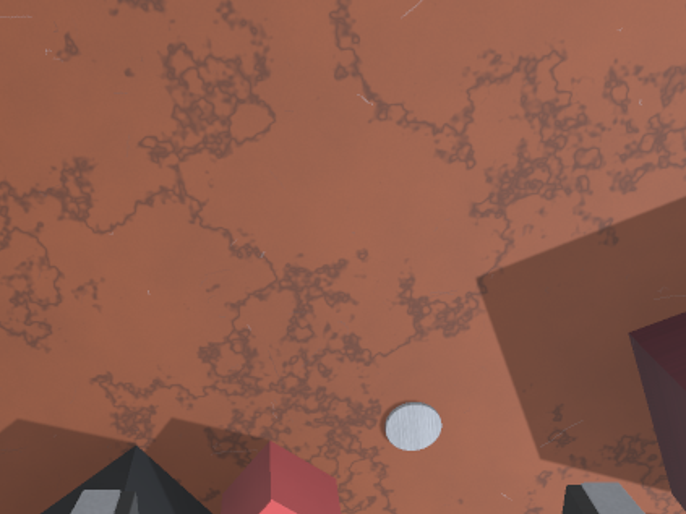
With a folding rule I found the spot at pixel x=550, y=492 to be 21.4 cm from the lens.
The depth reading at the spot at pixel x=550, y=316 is 19 cm.
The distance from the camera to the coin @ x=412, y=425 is 19.8 cm.
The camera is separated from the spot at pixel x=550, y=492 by 21.4 cm.
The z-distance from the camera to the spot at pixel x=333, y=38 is 15.5 cm.
